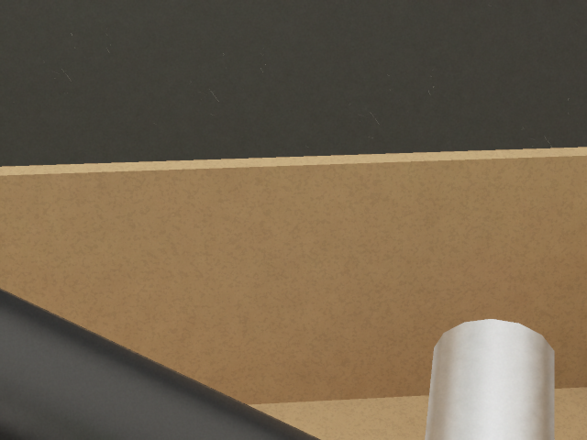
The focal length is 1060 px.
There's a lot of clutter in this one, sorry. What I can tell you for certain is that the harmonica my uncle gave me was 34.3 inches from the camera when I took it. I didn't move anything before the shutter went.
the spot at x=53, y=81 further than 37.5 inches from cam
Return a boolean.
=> False
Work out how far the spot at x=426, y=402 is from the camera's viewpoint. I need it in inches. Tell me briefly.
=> Along the camera's viewing axis, the spot at x=426, y=402 is 11.2 inches out.
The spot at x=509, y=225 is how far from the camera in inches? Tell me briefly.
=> The spot at x=509, y=225 has a depth from the camera of 10.3 inches.
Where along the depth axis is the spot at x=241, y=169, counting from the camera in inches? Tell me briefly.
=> The spot at x=241, y=169 has a depth from the camera of 9.7 inches.
